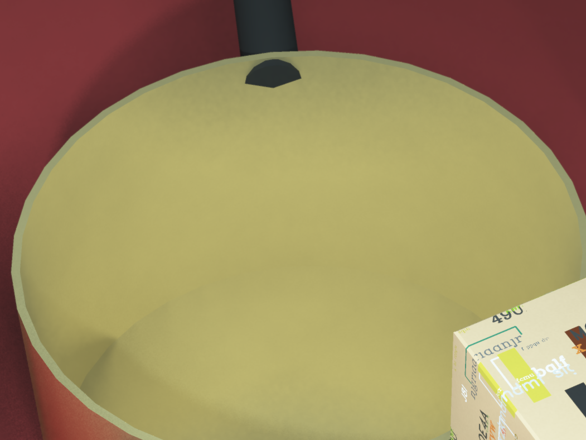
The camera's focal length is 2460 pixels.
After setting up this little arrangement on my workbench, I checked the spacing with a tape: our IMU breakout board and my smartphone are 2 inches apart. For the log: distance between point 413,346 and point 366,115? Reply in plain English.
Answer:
Going straight from point 413,346 to point 366,115 covers 3.8 inches.
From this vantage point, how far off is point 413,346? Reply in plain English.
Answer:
The z-distance from the camera to point 413,346 is 37.9 inches.
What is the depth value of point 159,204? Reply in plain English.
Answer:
The camera is separated from point 159,204 by 37.3 inches.
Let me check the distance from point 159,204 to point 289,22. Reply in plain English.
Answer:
Point 159,204 and point 289,22 are 3.4 inches apart.
